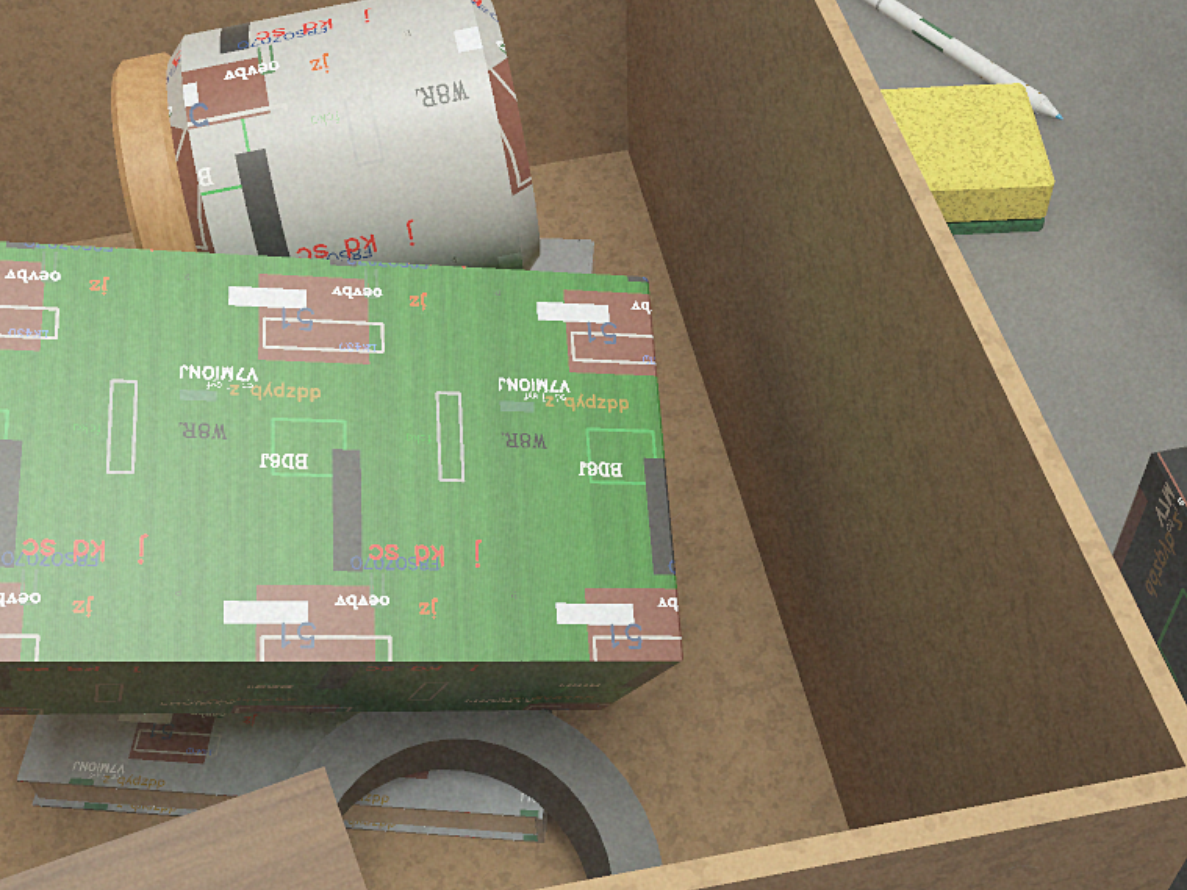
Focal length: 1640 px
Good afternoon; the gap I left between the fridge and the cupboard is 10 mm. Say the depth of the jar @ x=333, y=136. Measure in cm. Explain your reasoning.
Actual size ~ 10.2 cm
Edges: (124, 198), (519, 120)
Size in the image = sqrt((519 - 124)**2 + (198 - 120)**2) = 403 px
Distance = focal length * actual size / size in the image = 1640 * 10.2 / 403 = 41.5 cm
